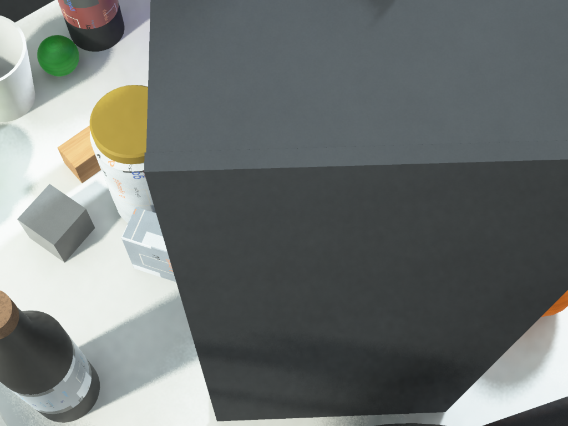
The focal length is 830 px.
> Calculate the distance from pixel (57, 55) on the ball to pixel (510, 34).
62.2 cm
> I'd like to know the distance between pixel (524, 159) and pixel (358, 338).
23.3 cm
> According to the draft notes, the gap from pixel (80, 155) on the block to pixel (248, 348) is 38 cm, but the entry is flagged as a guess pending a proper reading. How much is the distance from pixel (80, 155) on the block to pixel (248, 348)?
36.7 cm
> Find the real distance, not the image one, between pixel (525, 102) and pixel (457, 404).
49.1 cm
